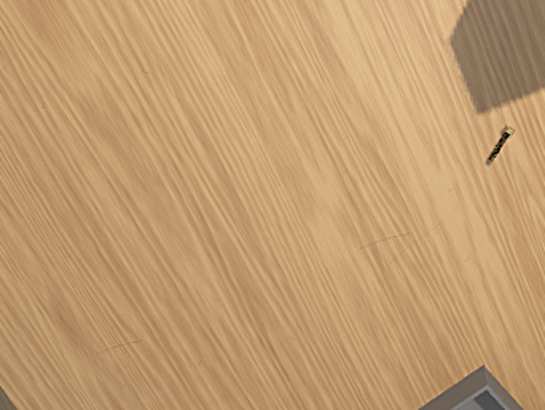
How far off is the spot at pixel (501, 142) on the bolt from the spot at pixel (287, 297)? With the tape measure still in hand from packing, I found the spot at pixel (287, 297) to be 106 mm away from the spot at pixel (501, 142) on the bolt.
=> 106 mm
